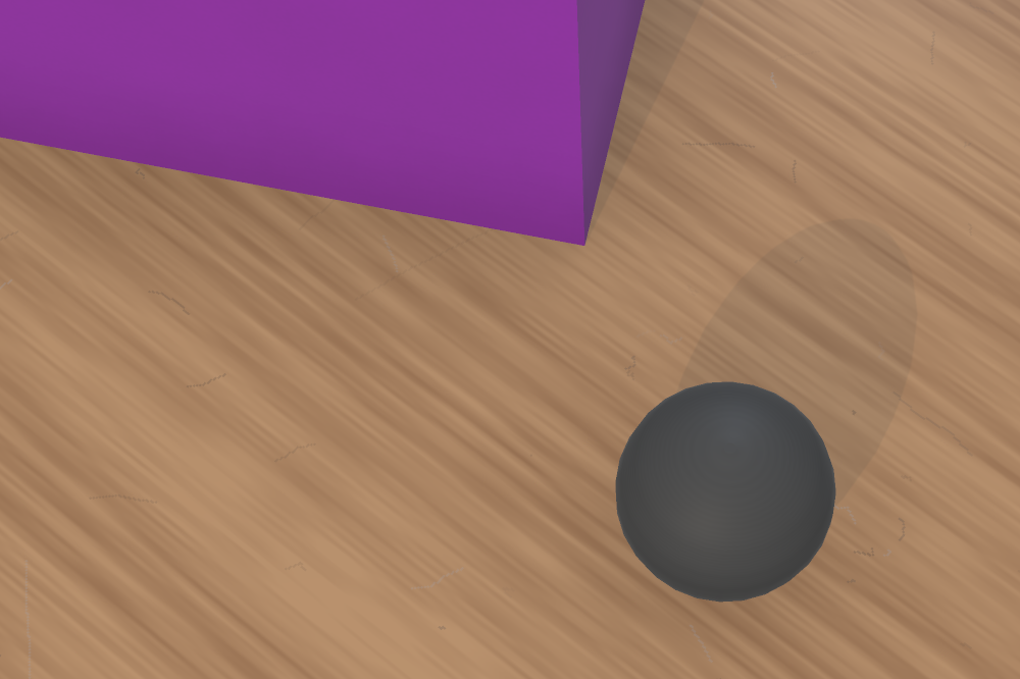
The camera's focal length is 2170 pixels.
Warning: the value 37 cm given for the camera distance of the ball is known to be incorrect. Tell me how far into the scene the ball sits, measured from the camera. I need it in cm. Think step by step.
Real span ≈ 3.9 cm
Endpoints: (647, 413), (803, 568)
Apparent span = √((803 - 647)² + (568 - 413)²) = 220 px
Depth = focal length × real span / apparent span = 2170 × 3.9 / 220 = 38.5 cm
